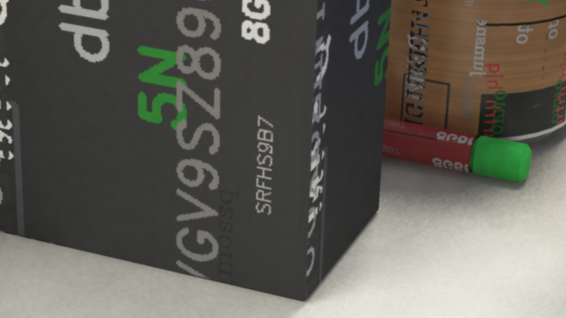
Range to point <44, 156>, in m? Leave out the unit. 0.3
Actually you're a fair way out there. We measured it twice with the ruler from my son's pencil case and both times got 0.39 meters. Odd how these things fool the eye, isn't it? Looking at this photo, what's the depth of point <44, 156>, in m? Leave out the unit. 0.39
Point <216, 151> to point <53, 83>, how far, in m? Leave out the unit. 0.04
